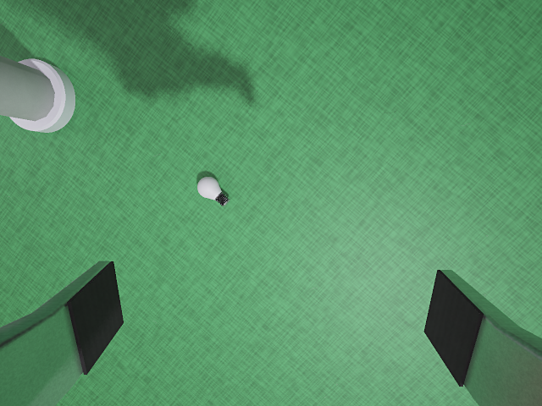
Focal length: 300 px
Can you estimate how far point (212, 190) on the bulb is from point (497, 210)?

34.3cm

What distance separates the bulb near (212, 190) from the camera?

36.3cm

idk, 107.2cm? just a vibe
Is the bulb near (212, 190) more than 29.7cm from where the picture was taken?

yes

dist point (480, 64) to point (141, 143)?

42cm

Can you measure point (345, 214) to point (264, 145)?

13.4cm

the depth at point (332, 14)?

35cm

